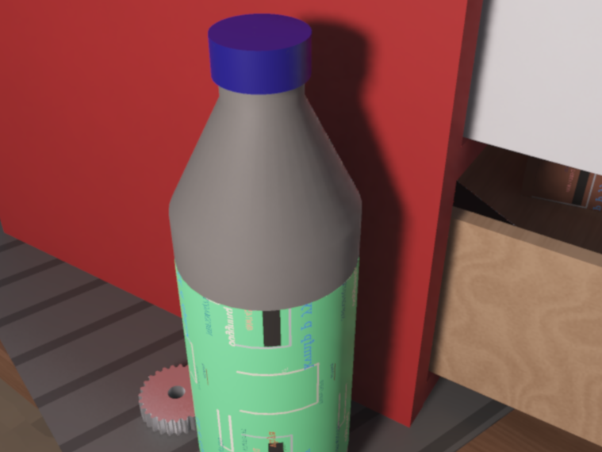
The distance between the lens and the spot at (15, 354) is 371 mm.
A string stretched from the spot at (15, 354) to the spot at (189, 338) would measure 161 mm.
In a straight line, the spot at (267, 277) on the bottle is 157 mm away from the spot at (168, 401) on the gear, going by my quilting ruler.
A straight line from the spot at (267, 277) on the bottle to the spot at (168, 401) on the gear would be 157 mm long.
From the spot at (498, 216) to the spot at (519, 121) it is 200 mm.
